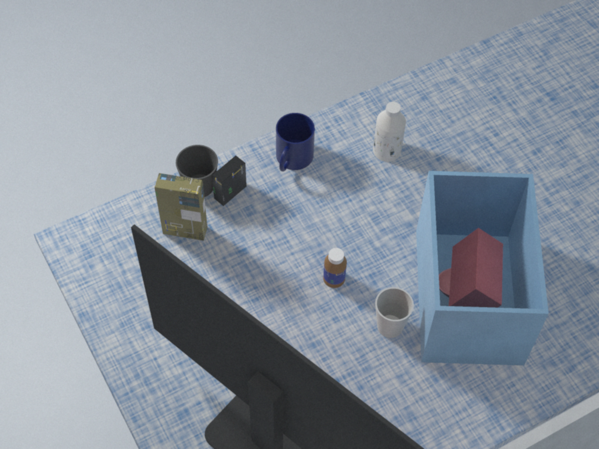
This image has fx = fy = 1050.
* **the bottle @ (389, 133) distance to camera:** 221 cm
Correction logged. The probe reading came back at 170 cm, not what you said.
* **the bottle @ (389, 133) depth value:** 170 cm
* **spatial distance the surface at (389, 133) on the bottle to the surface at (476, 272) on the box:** 31 cm
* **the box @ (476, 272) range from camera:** 151 cm
